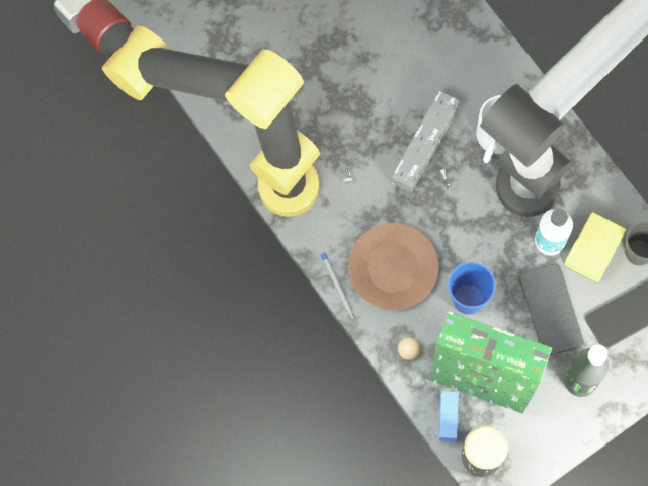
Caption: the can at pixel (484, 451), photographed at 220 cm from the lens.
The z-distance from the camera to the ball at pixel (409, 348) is 230 cm.
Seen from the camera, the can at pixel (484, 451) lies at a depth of 220 cm.
